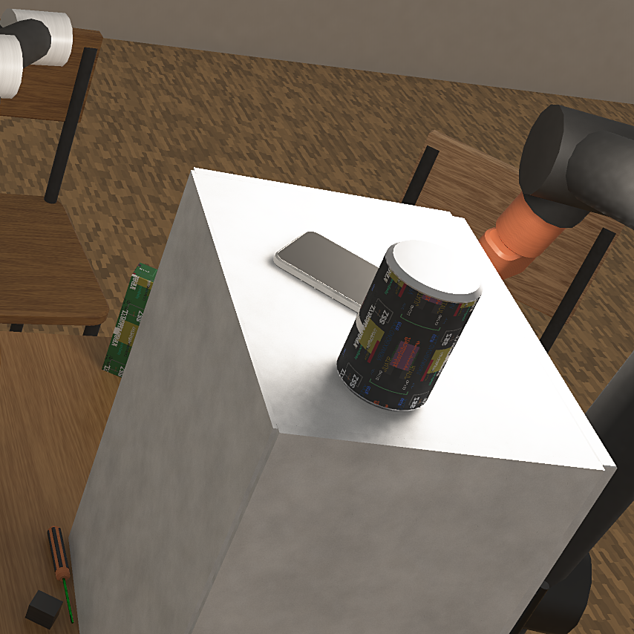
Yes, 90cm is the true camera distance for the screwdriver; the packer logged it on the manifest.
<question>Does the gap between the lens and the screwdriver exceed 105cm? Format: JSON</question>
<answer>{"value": false}</answer>
